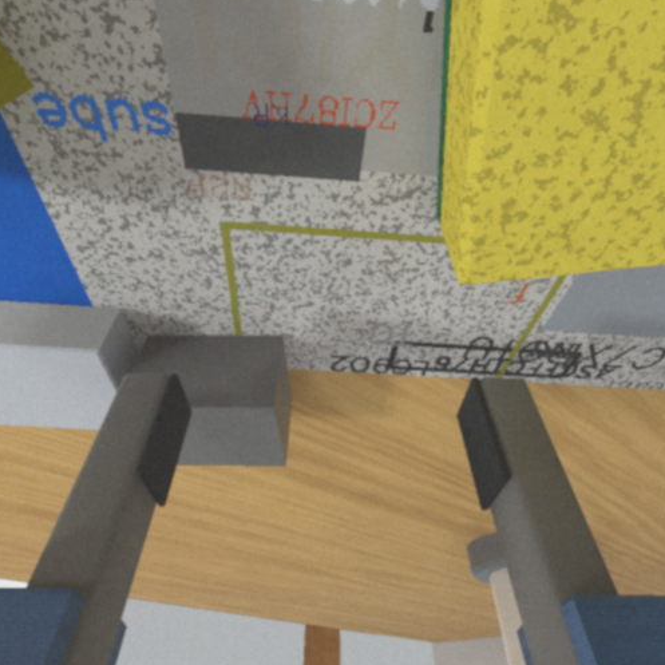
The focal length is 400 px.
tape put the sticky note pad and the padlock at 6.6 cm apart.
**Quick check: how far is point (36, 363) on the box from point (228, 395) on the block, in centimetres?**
6.5

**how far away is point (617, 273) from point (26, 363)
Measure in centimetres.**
19.6

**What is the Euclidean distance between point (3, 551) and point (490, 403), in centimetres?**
48.9

